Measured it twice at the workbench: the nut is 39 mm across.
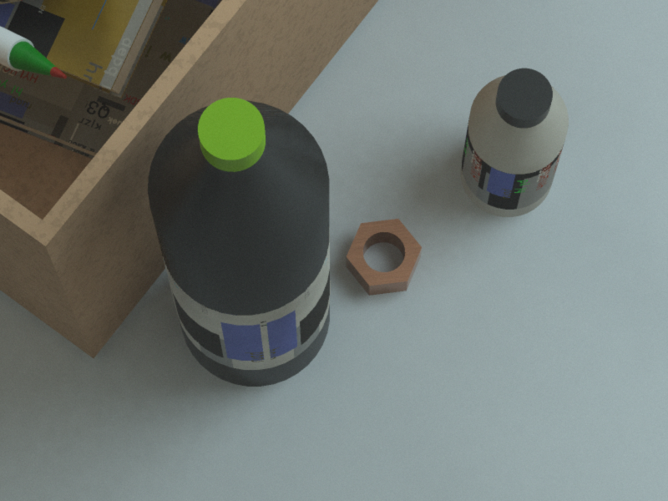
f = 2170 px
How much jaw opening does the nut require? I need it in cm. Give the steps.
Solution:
Physical size ≈ 3.9 cm (given)
There's nothing to calculate: the width is 3.9 cm.
